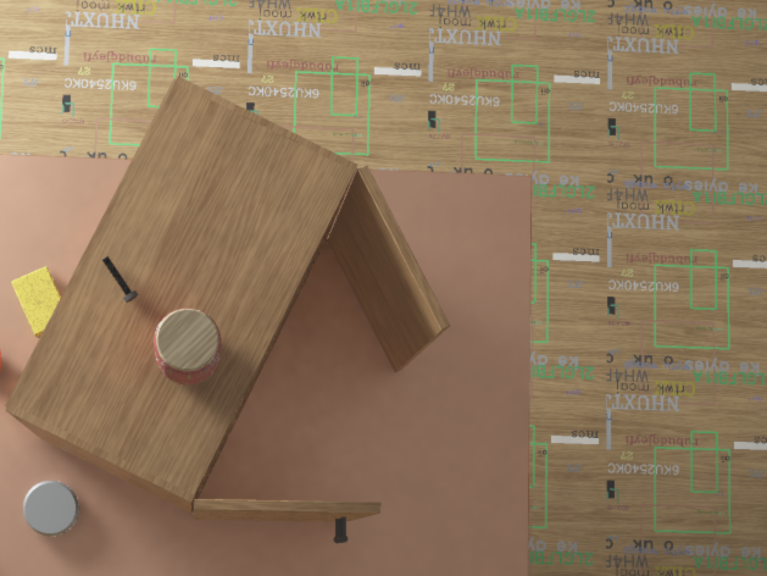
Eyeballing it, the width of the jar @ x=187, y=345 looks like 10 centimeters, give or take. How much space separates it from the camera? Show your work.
Actual span ≈ 7.7 cm
Opposite edges: (155, 347), (220, 347)
Span in pixels = 220 - 155 = 65 px
Focal length ≈ 1600 px
Distance from the camera = focal length * actual span / span in pixels = 1600 * 7.7 / 65 = 189.5 cm
